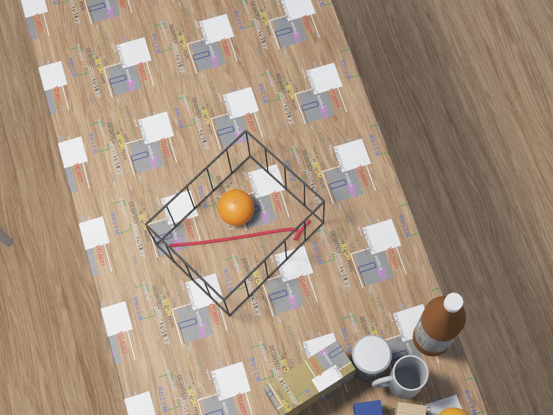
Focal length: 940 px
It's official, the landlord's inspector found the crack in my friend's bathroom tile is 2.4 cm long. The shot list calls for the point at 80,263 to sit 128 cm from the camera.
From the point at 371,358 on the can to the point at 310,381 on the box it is 12 cm.
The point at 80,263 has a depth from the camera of 281 cm.
